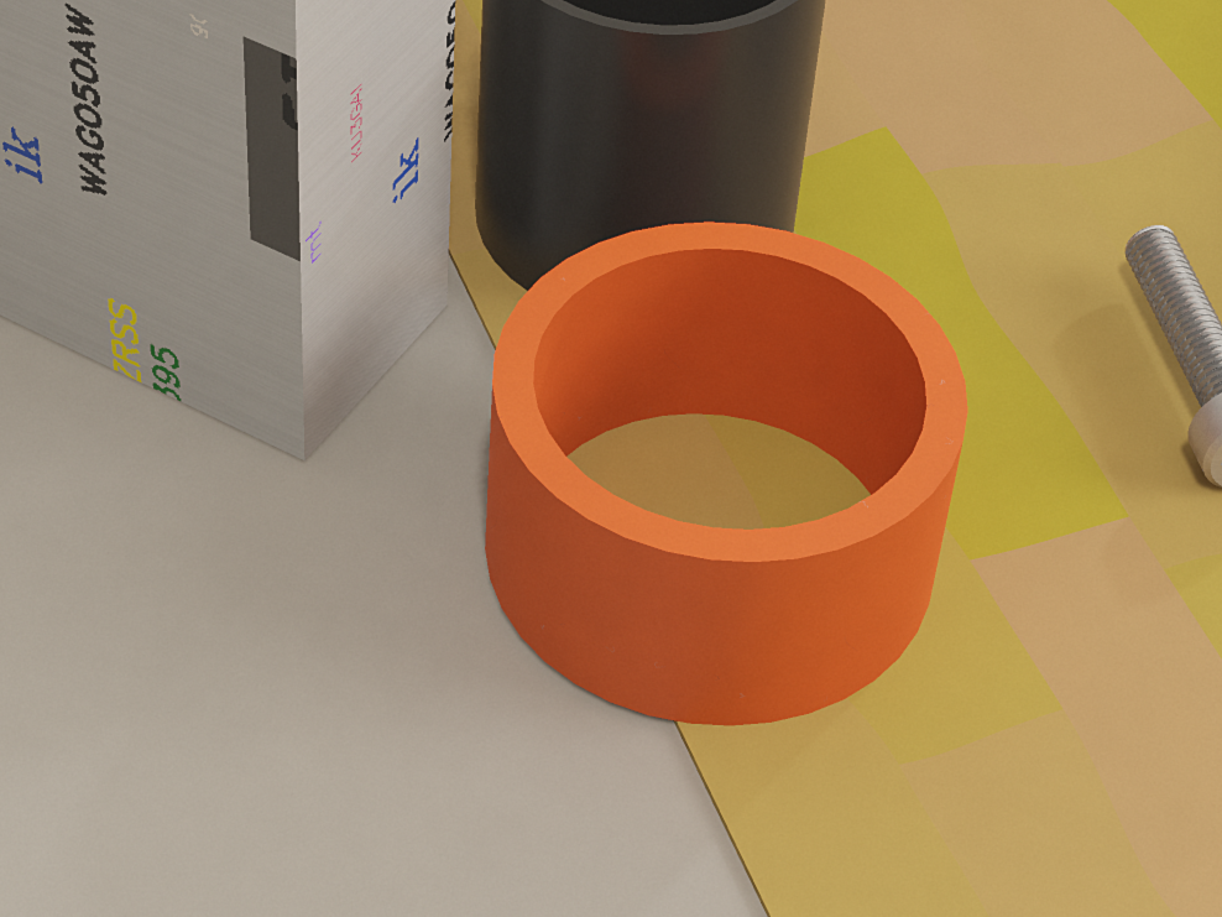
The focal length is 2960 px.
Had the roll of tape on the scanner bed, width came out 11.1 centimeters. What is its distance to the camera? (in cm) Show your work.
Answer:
Physical span ≈ 11.1 cm (as stated)
Edges: (490, 427), (946, 519)
Span in pixels = √((946 − 490)² + (519 − 427)²) = 465 px
Distance = focal length × physical span ÷ span in pixels = 2960 × 11.1 ÷ 465 = 70.7 cm
